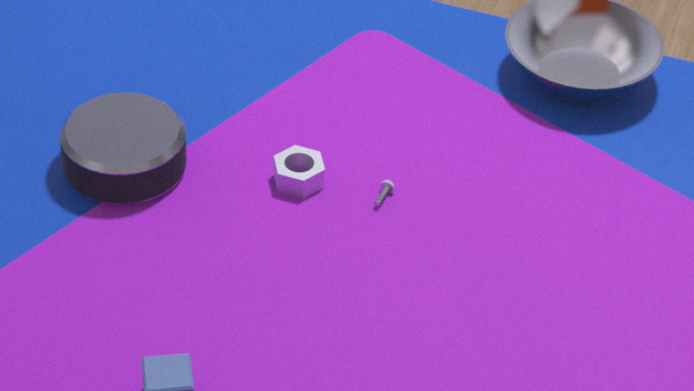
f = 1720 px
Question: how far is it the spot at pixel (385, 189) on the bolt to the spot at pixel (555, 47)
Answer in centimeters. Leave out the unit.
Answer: 21.4

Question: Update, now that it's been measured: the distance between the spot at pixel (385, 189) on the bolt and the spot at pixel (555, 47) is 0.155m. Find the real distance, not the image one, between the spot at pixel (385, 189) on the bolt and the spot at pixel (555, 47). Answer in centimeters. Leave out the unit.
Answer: 15.5

